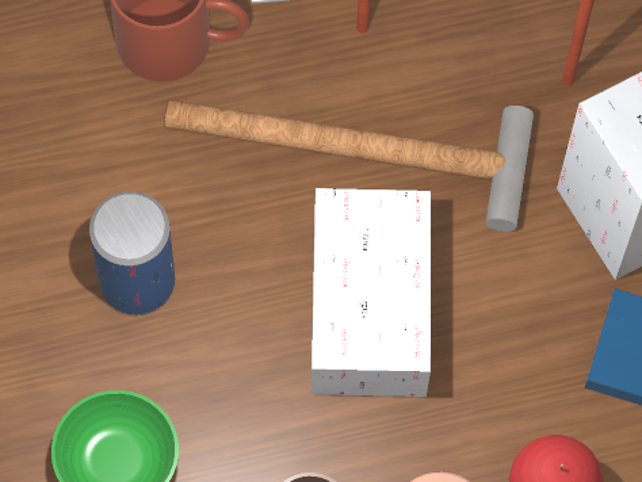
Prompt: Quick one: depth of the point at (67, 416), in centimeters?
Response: ~206 cm

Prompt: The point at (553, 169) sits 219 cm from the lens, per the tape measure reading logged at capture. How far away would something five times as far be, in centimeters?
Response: 1095 cm

